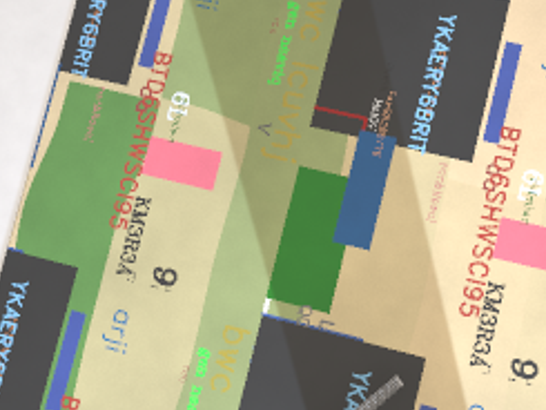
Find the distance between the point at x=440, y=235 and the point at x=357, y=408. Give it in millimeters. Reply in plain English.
86mm or so.
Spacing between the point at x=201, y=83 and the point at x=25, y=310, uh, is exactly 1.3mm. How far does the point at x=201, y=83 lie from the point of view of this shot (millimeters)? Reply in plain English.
Approximately 286mm.
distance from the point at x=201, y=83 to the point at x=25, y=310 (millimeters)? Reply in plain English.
That 1.3mm doesn't fit this picture. I'd estimate 139mm.
